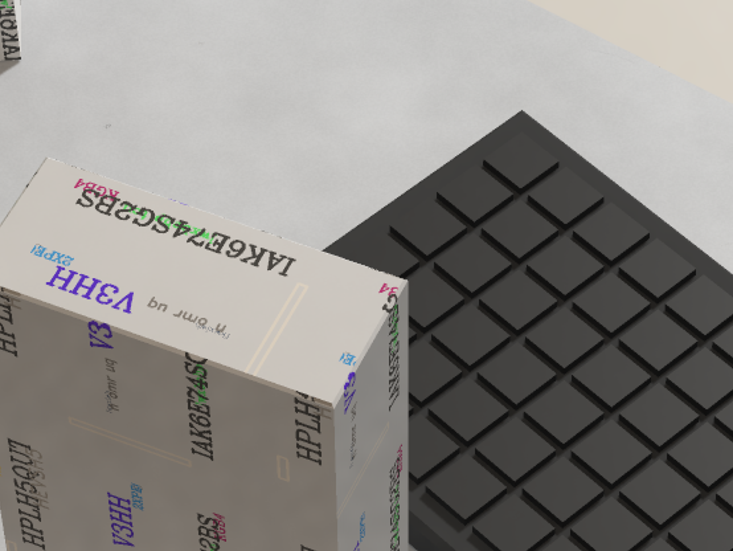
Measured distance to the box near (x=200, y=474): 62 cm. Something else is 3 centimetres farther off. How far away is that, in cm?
65 centimetres

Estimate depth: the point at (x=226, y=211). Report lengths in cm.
78.7 centimetres

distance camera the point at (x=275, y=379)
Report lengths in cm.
59.1 centimetres

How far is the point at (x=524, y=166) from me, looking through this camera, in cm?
77.7 centimetres

